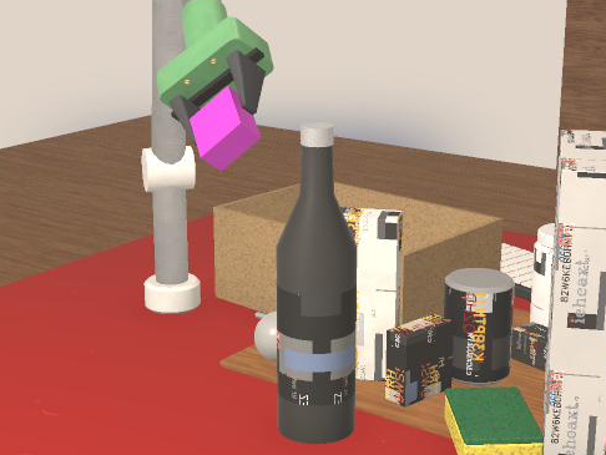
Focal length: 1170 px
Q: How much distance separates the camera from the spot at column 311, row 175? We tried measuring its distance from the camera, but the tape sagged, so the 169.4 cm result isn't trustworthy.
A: 106 cm
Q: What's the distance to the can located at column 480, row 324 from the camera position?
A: 121.1 cm
